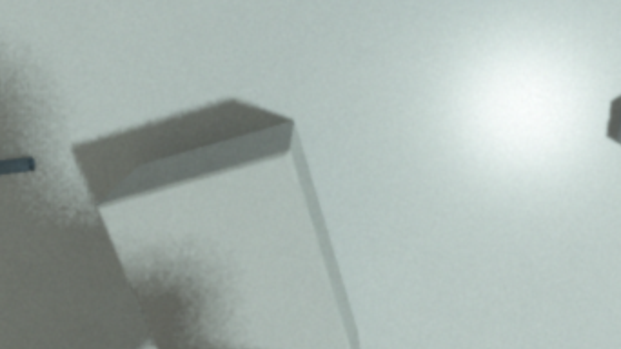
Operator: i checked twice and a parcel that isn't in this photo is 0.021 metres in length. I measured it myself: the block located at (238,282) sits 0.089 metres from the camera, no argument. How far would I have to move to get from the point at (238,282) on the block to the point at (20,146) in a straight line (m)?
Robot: roughly 0.05 metres
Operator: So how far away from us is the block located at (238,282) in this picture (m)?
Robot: 0.089 metres
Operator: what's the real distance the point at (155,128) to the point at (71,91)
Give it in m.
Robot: roughly 0.015 metres
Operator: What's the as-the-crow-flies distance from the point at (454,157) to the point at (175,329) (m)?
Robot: roughly 0.056 metres
